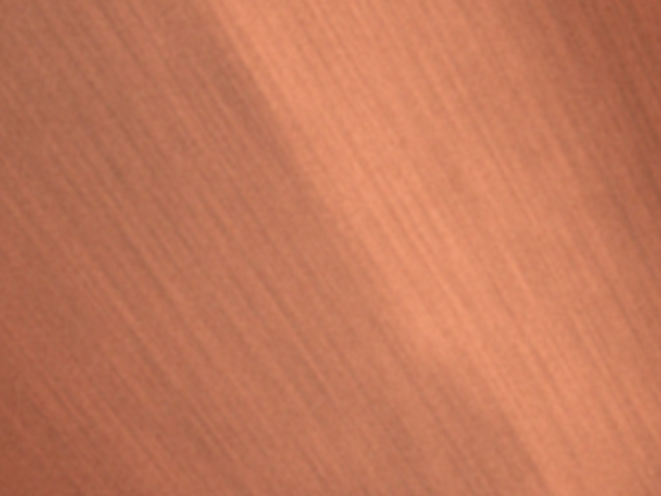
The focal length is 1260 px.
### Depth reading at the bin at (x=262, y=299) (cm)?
23.4 centimeters

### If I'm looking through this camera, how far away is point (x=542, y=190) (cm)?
22.8 centimeters

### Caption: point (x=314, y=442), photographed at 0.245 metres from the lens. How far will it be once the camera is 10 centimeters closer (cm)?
14.5 centimeters

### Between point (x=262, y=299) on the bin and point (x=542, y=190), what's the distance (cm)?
5.4 centimeters

